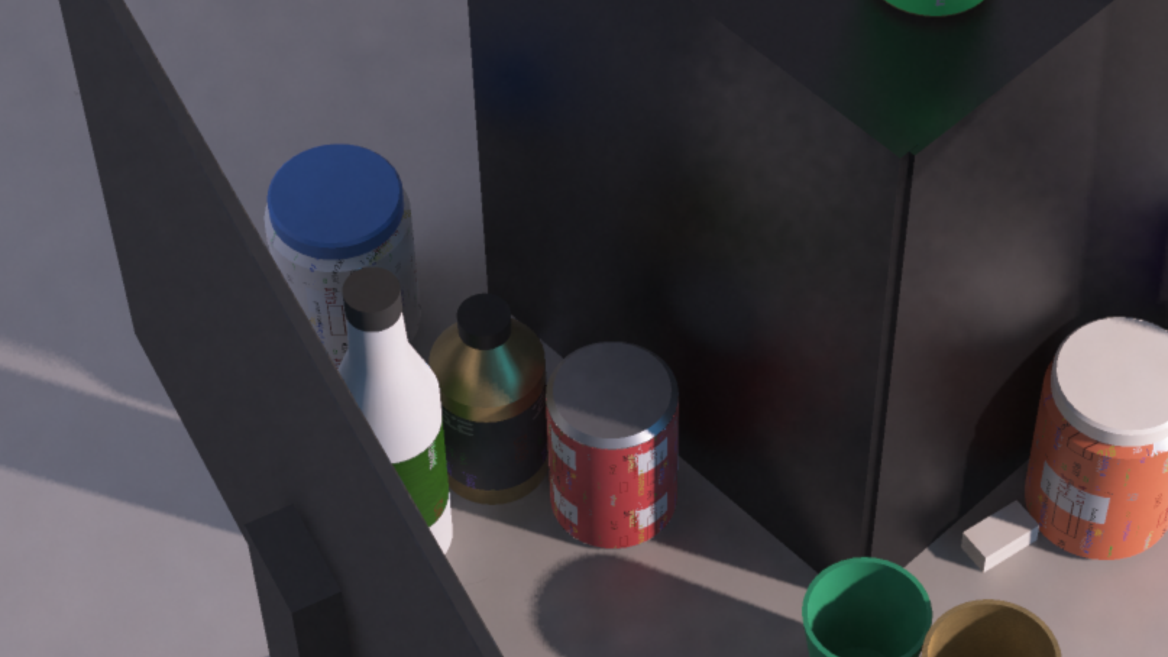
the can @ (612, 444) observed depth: 5.4 ft
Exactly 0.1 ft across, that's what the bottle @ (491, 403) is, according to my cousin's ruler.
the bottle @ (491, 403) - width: 0.1 ft
